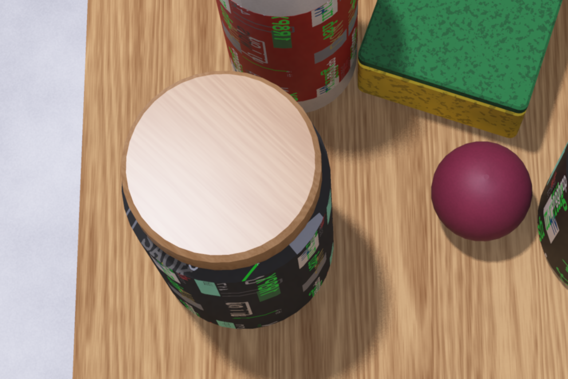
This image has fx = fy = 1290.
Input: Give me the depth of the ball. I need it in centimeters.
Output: about 49.4 centimetres
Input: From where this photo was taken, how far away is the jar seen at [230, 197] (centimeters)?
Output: about 42.1 centimetres
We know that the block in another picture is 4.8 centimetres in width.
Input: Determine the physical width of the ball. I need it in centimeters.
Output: about 3.9 centimetres
